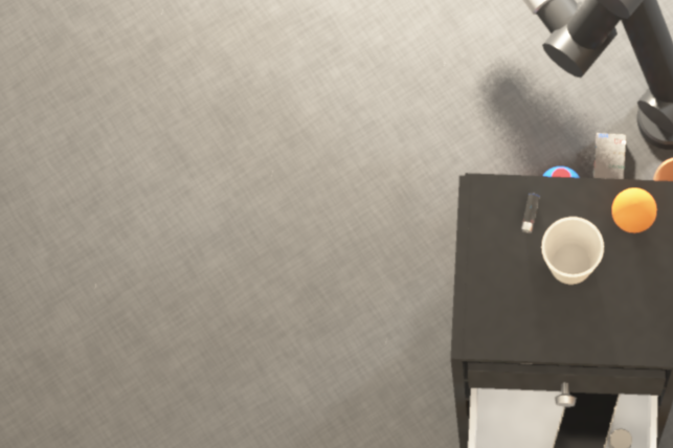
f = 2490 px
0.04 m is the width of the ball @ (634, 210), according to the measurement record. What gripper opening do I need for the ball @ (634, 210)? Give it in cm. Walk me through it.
True size ≈ 4.0 cm (given)
So the width is 4.0 cm.
